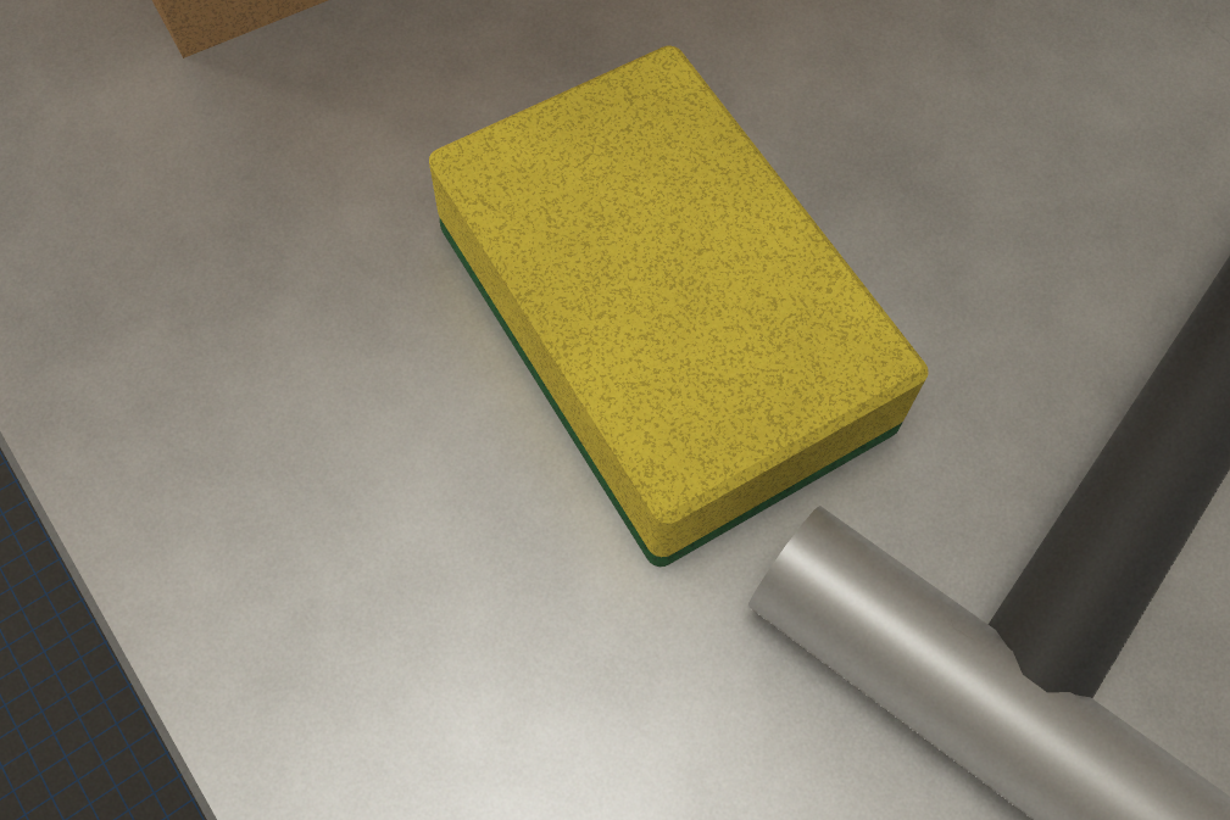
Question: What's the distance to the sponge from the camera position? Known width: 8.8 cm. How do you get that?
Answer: Actual size = 8.8 cm (as stated)
Edge pixels: (533, 374), (802, 206)
Apparent size = √((802 - 533)² + (374 - 206)²) = 317 px
Focal length ≈ 1290 px
Depth = focal length × actual size / apparent size = 1290 × 8.8 / 317 = 35.8 cm
